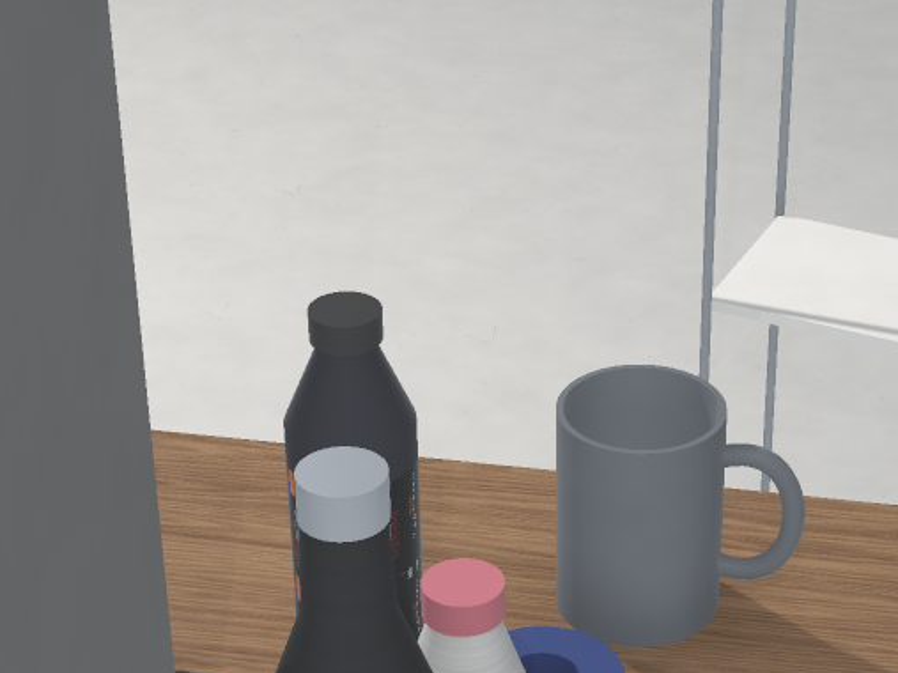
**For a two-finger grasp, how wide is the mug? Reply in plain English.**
The mug has a width of 10.7 centimeters.

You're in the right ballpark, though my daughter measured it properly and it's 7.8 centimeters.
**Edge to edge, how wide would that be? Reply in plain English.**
The true width of the mug is 7.8 centimeters.

